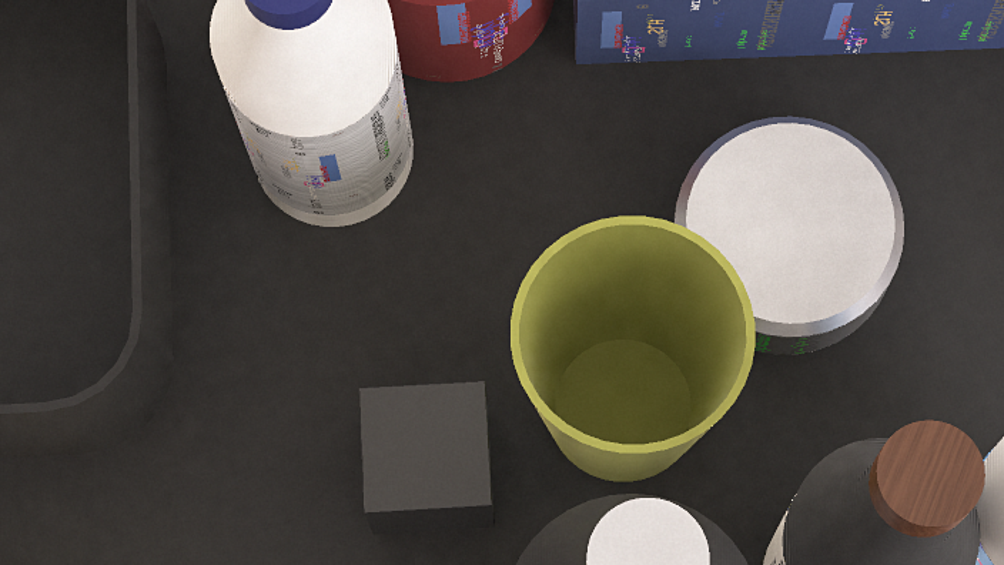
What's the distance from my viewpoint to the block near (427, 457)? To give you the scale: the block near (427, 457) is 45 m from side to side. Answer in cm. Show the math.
45 m can't be right, so I'll go by the picture.
Real span ≈ 4.5 cm
Edge pixels: (362, 461), (489, 454)
Span in pixels = sqrt((489 - 362)^2 + (461 - 454)^2) = 127 px
Focal length ≈ 2390 px
Depth = focal length * real span / span in pixels = 2390 * 4.5 / 127 = 84.7 cm
